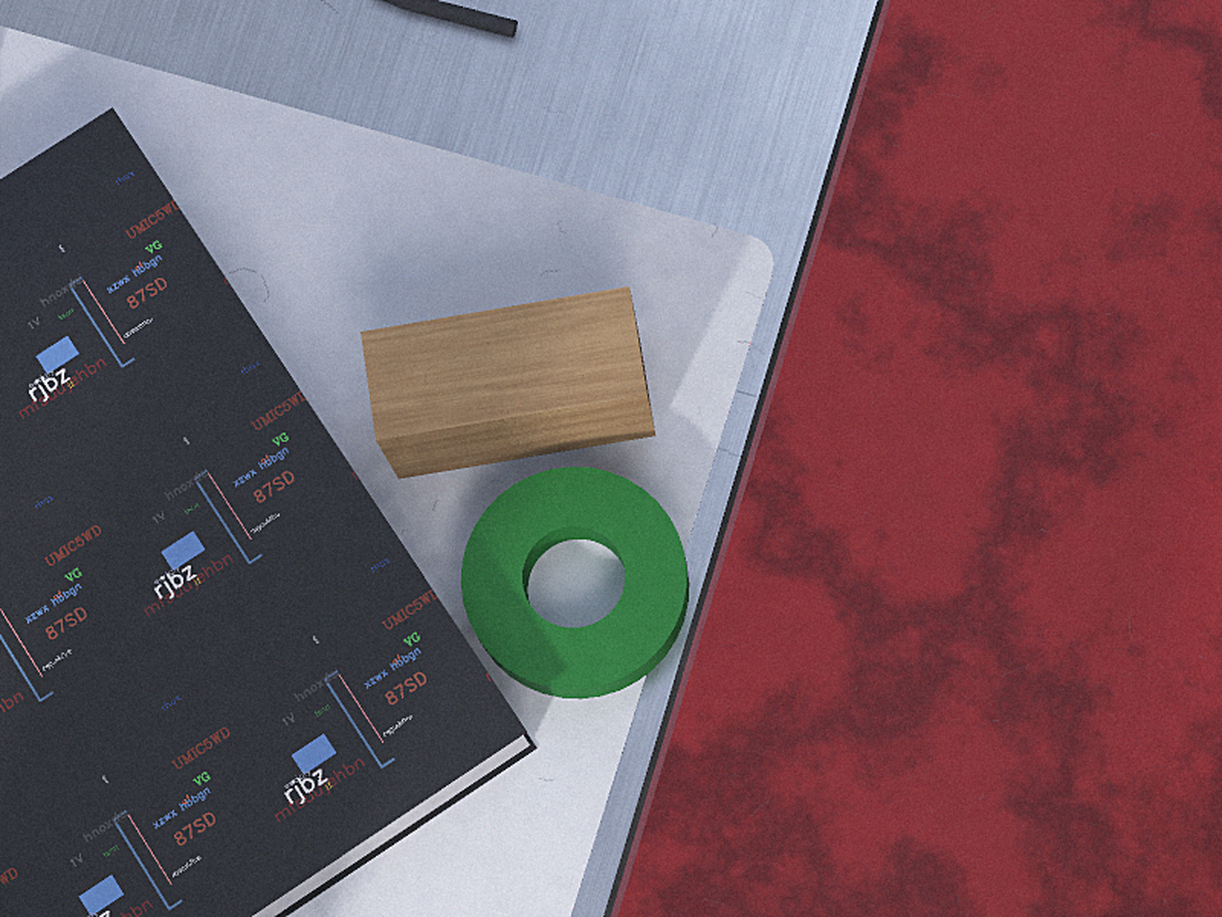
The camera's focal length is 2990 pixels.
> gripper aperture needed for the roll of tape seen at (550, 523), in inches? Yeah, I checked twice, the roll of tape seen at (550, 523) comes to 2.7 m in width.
I think there's been a mix-up: it looks like 2.7 inches, not 2.7 m.
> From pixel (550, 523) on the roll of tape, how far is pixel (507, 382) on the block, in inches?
2 inches
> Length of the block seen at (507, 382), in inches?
3.3 inches
